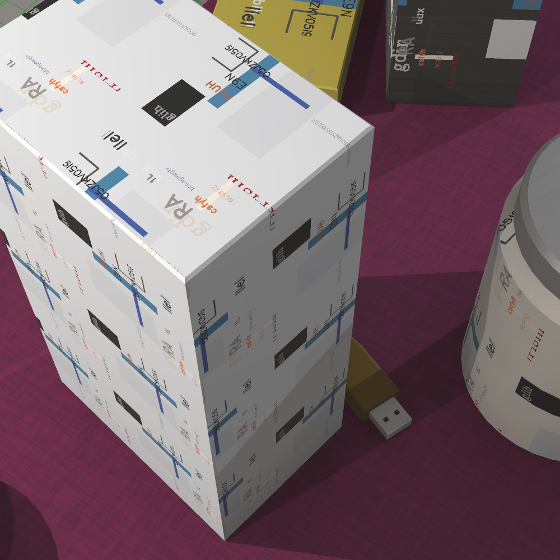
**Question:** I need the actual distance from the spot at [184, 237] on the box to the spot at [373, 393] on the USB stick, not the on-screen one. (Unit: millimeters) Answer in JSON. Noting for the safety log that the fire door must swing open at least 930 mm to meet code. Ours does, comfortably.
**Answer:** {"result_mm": 182}

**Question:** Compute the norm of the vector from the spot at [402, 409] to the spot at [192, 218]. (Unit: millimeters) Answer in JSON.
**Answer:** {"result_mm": 185}

